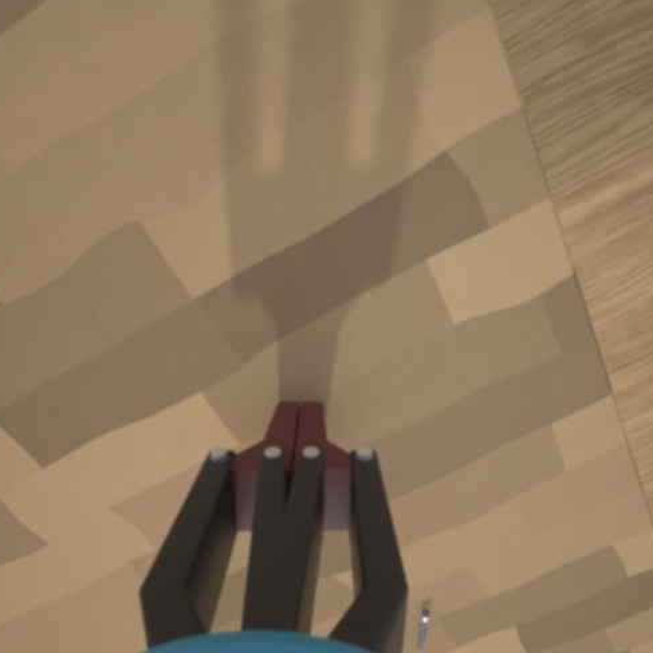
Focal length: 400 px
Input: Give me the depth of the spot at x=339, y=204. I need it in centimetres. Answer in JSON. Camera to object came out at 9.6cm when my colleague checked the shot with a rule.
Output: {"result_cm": 9.6}
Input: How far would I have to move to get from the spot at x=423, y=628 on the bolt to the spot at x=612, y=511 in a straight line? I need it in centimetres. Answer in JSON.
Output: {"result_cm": 7.9}
